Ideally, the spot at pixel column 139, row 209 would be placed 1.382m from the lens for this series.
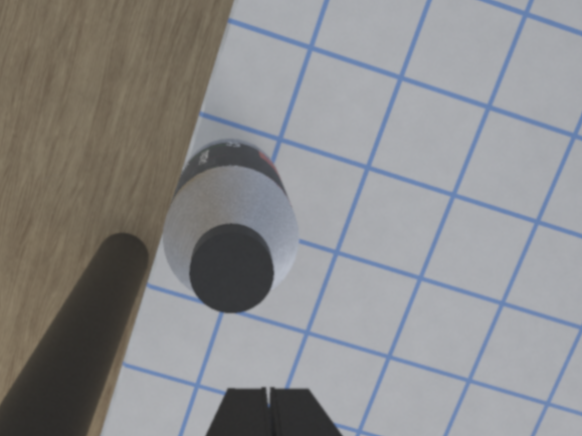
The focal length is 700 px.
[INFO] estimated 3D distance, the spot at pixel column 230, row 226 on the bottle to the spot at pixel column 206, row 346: 0.178m.
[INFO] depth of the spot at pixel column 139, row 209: 1.194m.
